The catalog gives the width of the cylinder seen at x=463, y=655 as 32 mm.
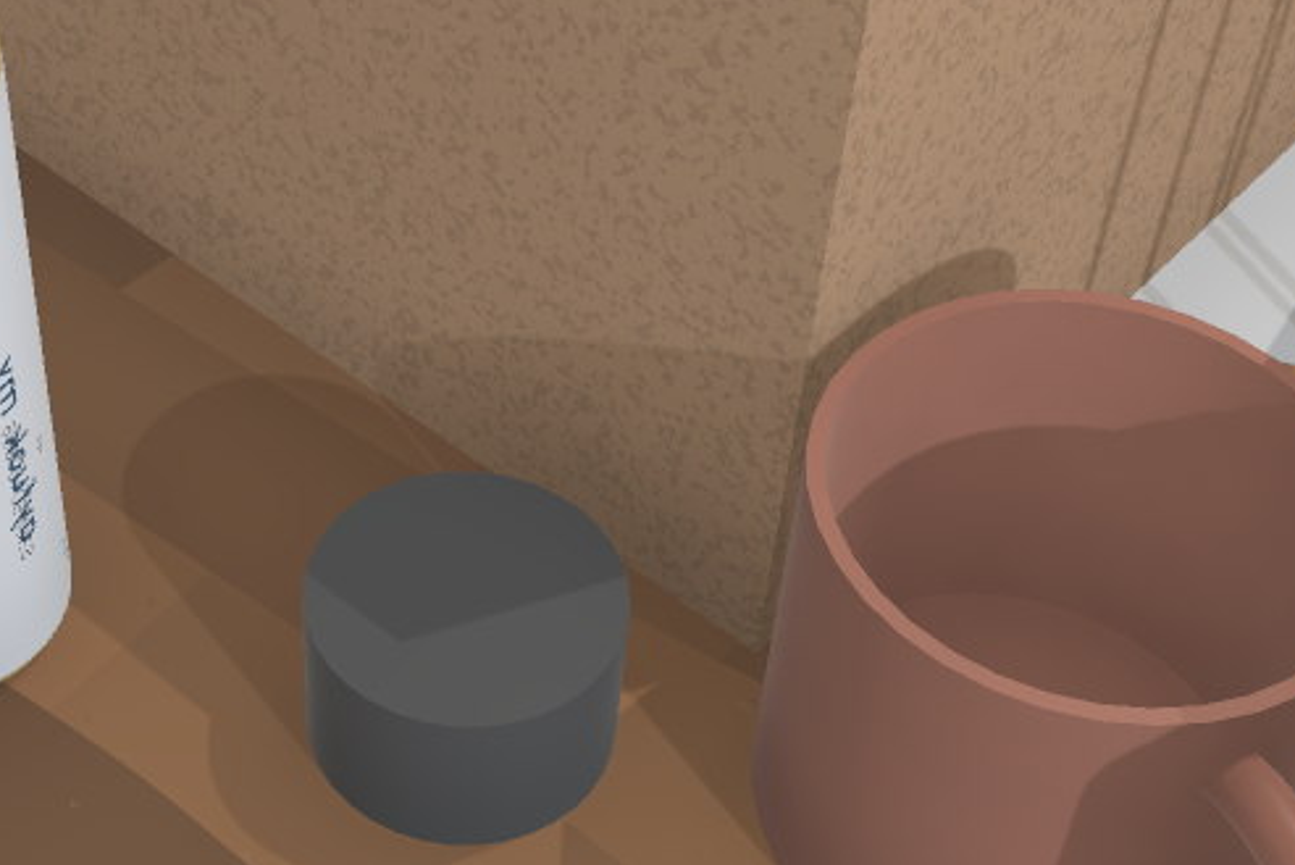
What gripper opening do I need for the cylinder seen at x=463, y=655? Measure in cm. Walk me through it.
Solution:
Actual size ≈ 3.2 cm, as given
No estimate is needed, so the answer is 3.2 cm.
